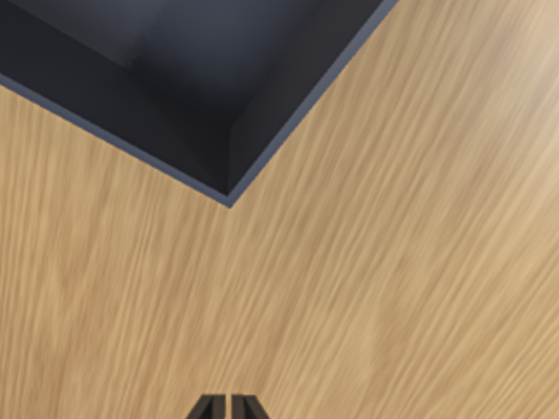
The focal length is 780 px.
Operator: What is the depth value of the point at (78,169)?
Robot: The depth of the point at (78,169) is 288 millimetres.
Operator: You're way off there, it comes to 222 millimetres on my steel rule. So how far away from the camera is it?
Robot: The depth of the point at (78,169) is 222 millimetres.
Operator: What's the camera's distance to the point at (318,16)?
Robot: The distance between the lens and the point at (318,16) is 193 millimetres.
